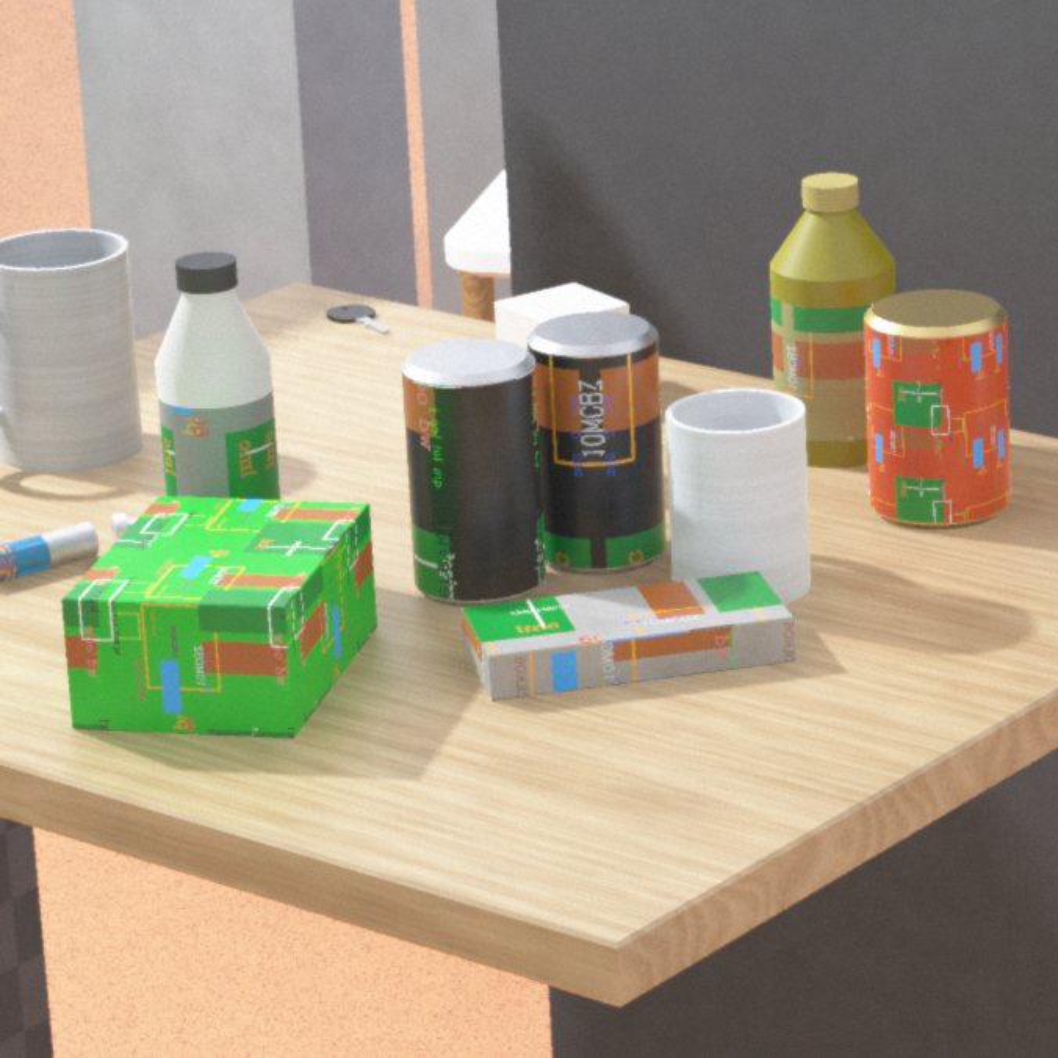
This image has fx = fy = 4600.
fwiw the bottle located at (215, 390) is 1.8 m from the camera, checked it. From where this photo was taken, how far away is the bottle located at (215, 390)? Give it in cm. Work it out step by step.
Depth = 180.0 cm (your figure)
There's nothing to calculate: the depth is 180.0 cm.
